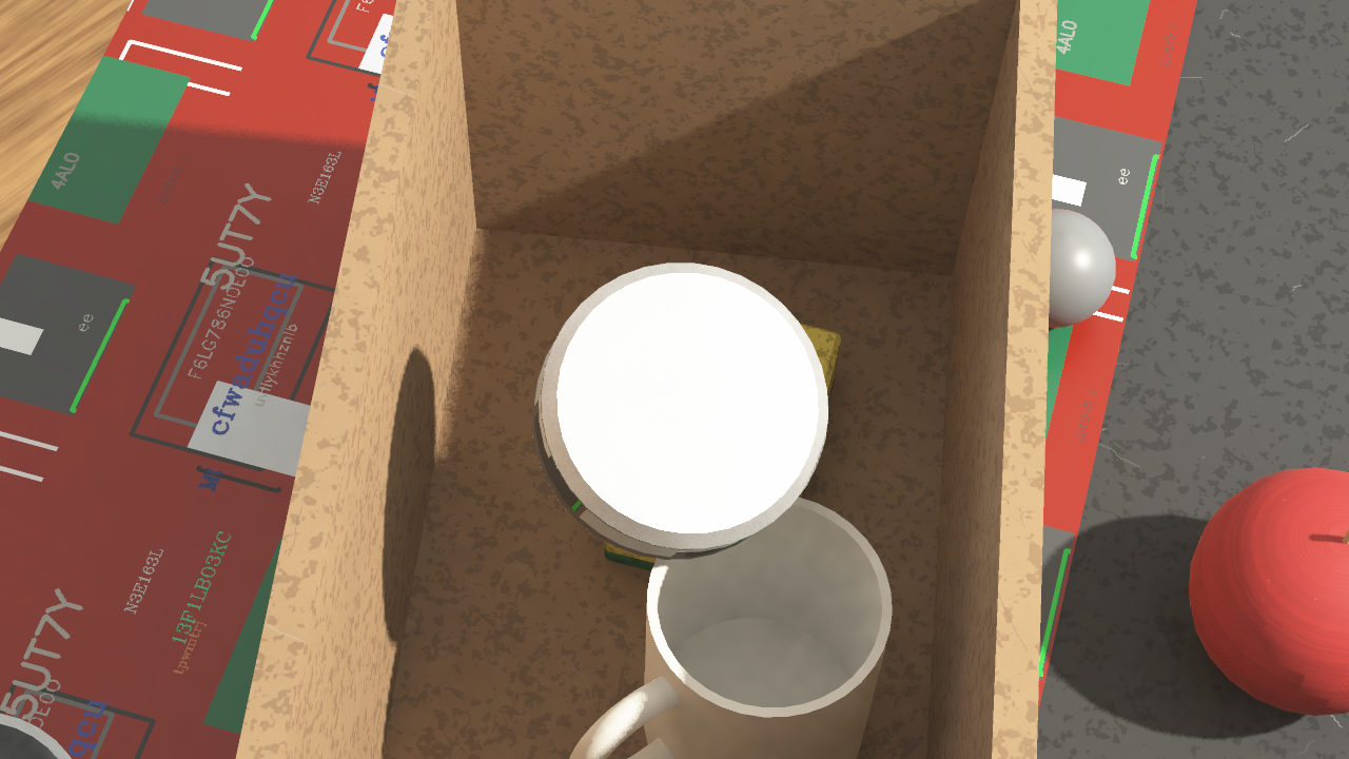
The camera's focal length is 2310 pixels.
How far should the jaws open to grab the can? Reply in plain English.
I'd estimate 84 mm.
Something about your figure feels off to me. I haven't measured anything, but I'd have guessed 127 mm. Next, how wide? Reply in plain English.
Maybe 84 mm.
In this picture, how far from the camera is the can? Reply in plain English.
Depth: 667 mm.
